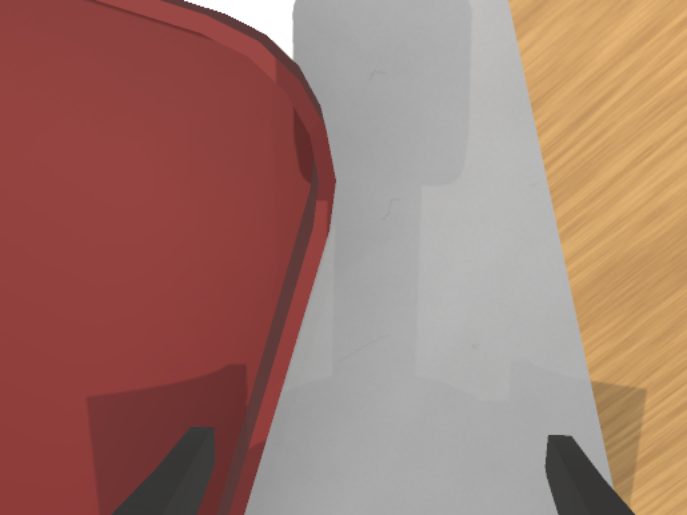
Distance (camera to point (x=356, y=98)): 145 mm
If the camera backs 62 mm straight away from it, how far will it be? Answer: 207 mm
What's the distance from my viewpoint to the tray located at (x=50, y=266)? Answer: around 149 mm
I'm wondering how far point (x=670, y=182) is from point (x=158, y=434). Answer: around 117 mm
